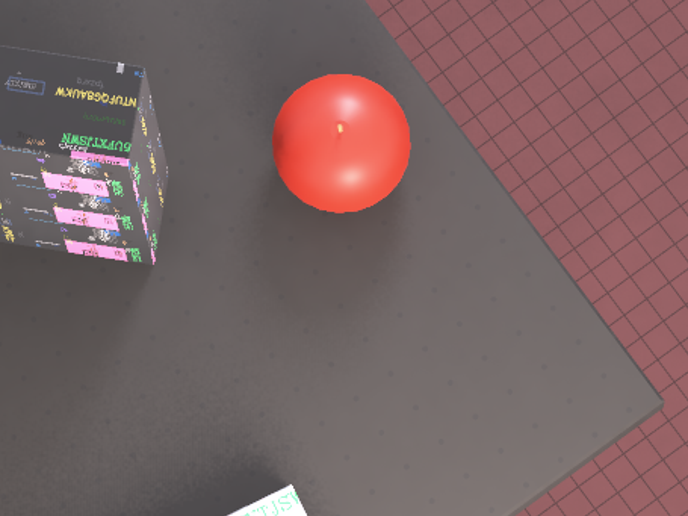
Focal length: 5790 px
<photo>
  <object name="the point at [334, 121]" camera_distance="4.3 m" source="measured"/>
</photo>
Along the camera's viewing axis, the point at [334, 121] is 4.3 m out.
